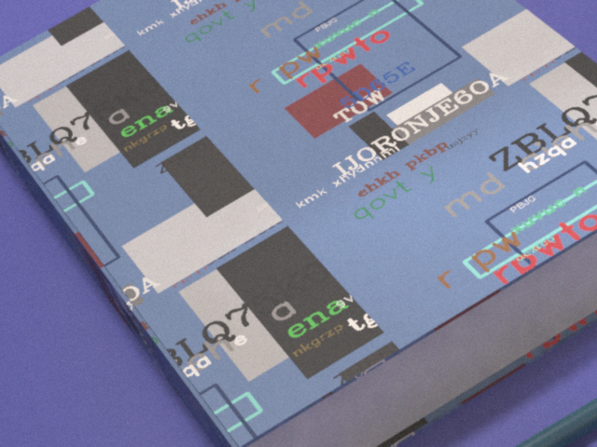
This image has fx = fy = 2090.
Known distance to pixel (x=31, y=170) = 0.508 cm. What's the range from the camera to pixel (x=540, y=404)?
Approx. 0.433 m.

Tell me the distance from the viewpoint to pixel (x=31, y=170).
About 0.508 m, going by the photo. Is 0.508 cm a typo?

